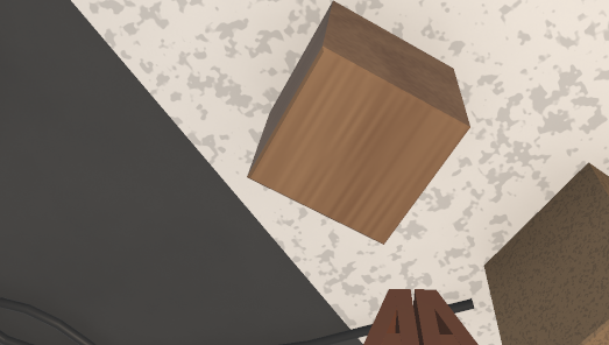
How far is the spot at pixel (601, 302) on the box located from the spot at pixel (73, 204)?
Estimated: 214 mm.

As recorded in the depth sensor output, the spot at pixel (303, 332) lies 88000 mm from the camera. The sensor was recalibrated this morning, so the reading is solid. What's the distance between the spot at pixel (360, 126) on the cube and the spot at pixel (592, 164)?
Estimated: 112 mm.

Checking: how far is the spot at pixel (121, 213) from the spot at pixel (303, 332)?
Straight line: 101 mm.

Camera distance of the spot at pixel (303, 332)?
It looks closer to 314 mm, so I'd double-check that 88000 mm.

